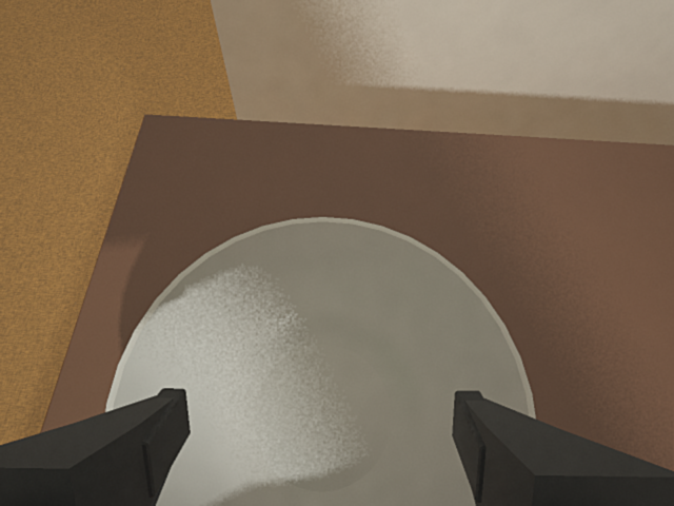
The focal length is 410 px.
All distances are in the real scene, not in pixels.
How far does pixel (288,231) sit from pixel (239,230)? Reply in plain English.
Going straight from pixel (239,230) to pixel (288,231) covers 3.1 inches.
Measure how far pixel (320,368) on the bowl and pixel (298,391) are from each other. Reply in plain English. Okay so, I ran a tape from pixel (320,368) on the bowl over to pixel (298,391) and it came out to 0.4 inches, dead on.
The vector from pixel (320,368) on the bowl to pixel (298,391) has a length of 0.4 inches.
